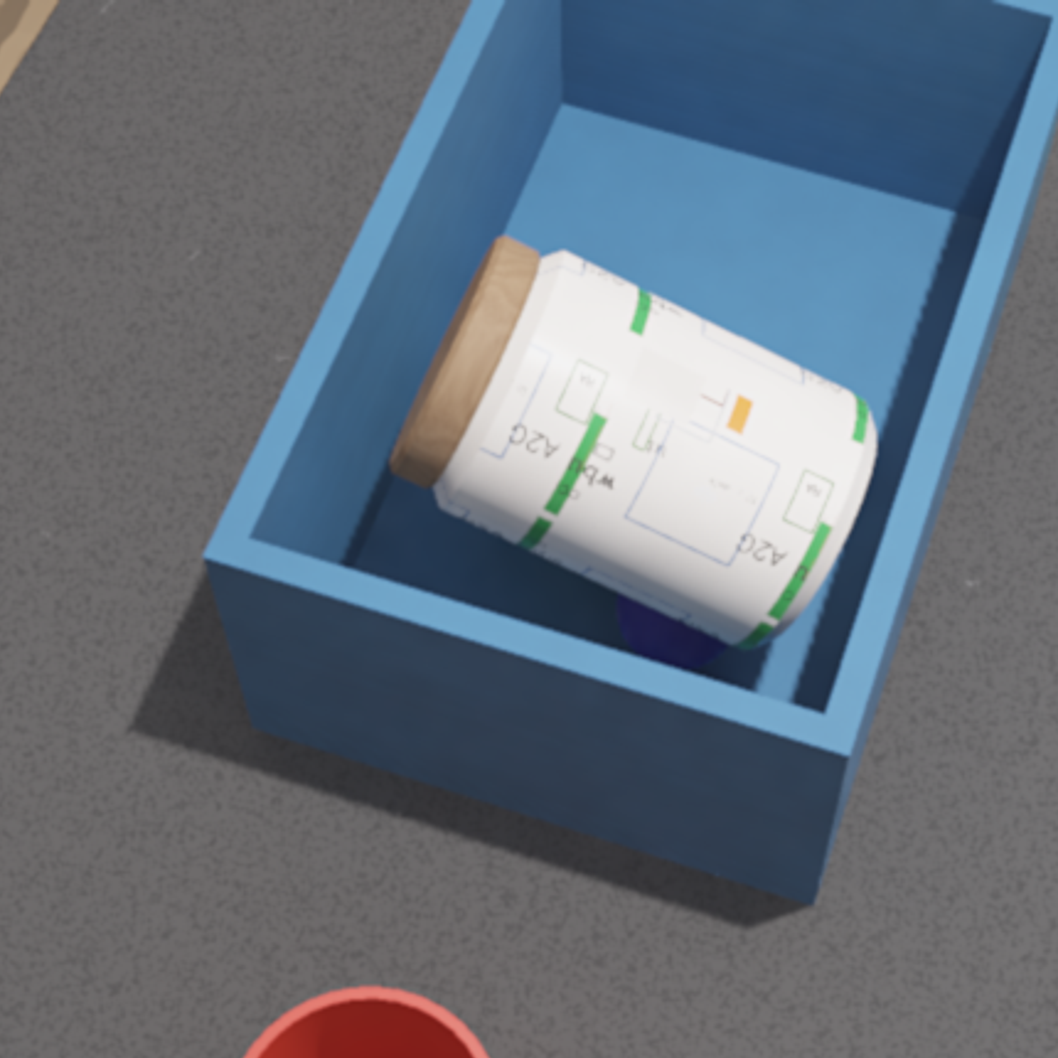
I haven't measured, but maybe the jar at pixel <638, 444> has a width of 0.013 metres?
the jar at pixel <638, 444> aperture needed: 0.085 metres.
